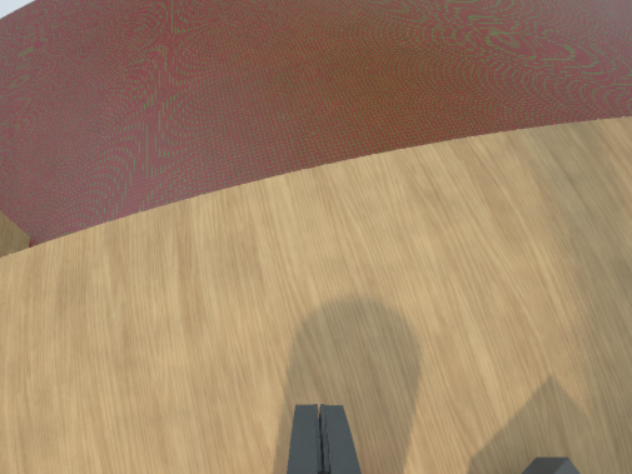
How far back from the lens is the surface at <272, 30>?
2045 mm
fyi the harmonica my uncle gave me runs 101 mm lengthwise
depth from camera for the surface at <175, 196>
1478 mm
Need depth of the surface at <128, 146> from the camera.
1634 mm
